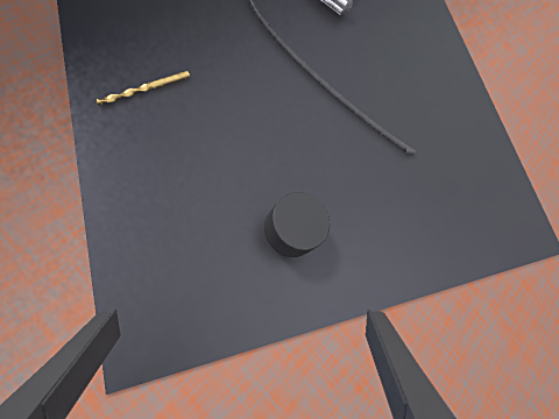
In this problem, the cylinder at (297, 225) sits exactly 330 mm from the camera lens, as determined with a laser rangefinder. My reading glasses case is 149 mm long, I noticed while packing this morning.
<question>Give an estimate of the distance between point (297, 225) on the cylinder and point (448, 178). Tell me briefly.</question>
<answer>Straight line: 235 mm.</answer>
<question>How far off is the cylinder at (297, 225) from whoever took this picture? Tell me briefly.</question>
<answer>330 mm from the camera.</answer>
